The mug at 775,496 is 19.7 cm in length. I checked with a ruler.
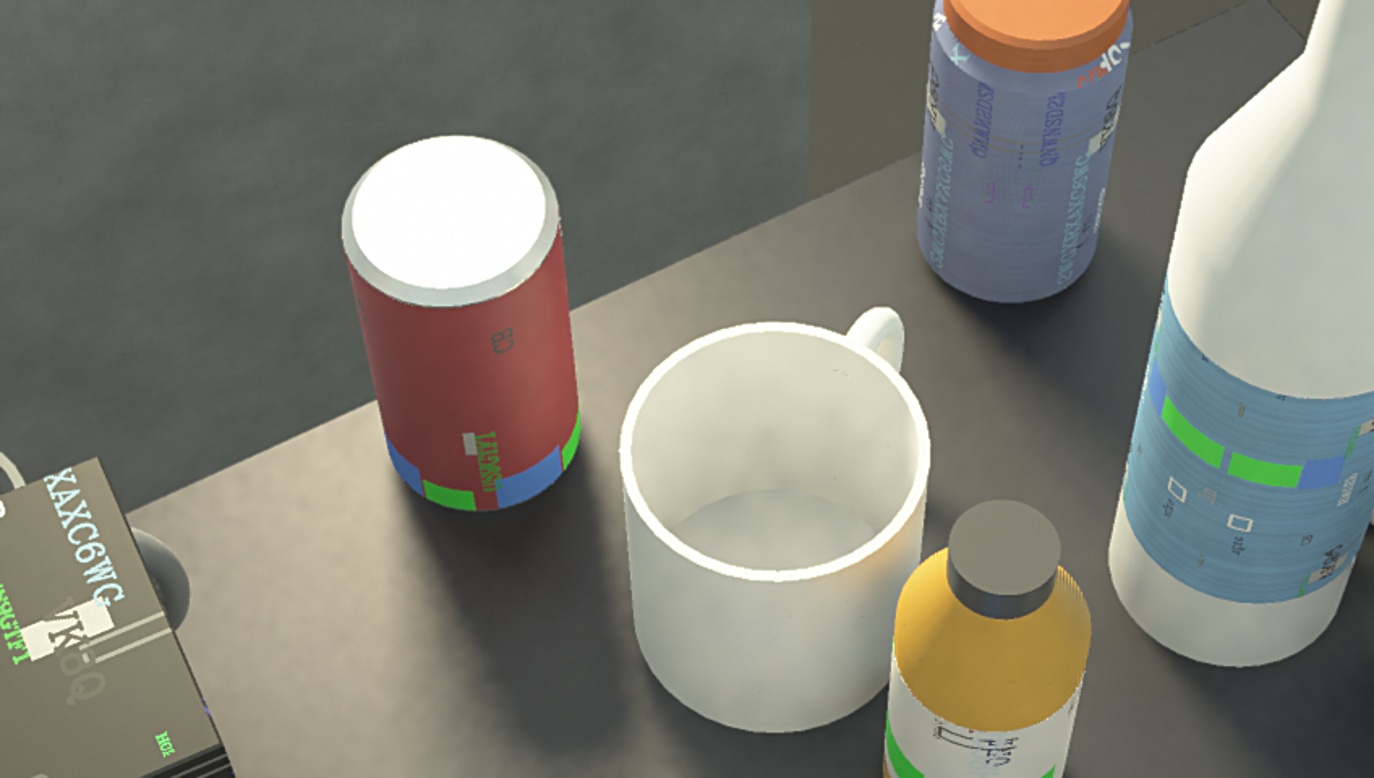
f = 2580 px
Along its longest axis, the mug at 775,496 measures 19.7 cm.
